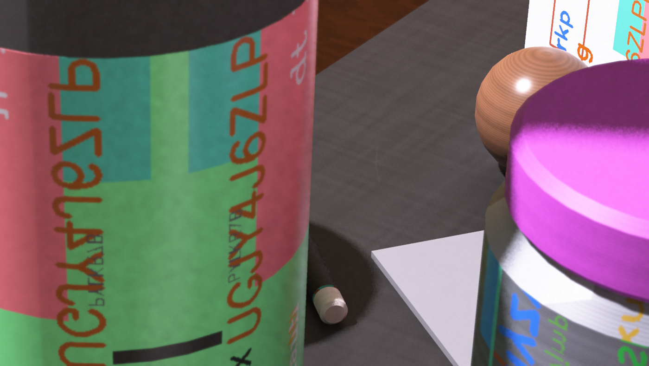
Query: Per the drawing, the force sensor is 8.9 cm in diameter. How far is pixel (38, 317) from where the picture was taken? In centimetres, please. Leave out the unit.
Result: 32.1
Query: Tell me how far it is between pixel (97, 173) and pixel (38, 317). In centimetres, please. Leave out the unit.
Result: 3.2
